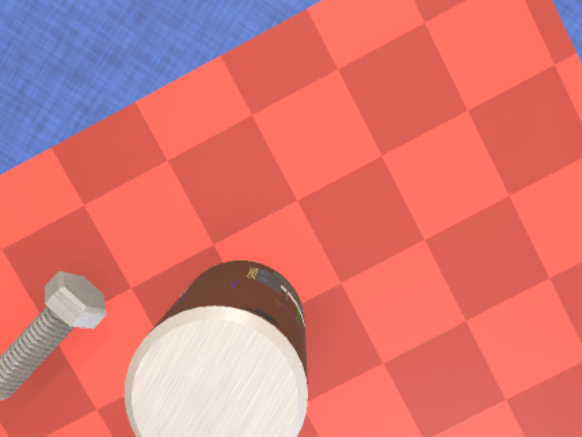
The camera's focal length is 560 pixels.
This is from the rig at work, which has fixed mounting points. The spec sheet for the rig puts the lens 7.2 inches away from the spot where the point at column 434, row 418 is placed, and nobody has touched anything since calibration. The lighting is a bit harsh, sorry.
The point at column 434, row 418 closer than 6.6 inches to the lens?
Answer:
no
